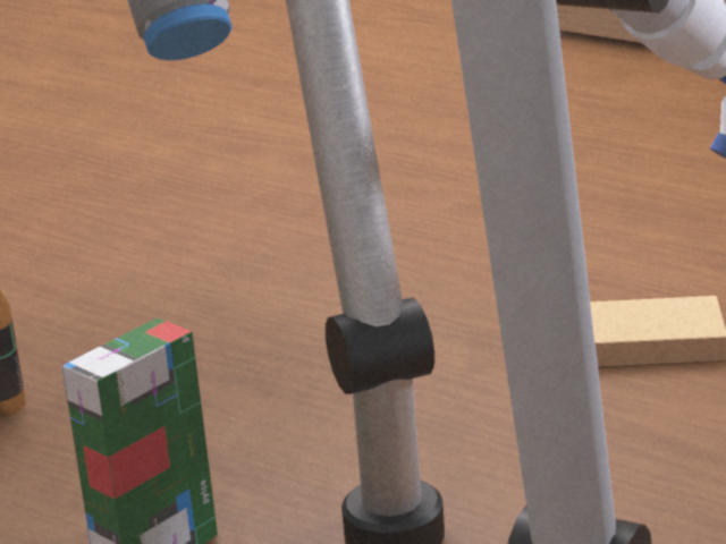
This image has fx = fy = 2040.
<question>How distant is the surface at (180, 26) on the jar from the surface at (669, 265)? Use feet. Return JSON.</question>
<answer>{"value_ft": 1.7}</answer>
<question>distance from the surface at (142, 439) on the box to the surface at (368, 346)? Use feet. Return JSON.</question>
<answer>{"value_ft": 0.6}</answer>
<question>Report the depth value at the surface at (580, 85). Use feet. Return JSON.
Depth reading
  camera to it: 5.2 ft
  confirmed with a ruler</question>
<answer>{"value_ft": 5.2}</answer>
